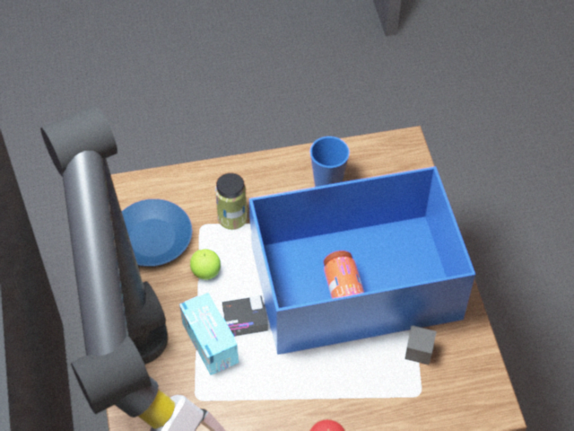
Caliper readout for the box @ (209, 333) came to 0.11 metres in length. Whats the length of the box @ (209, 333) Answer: 0.11 metres
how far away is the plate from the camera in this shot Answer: about 1.75 metres
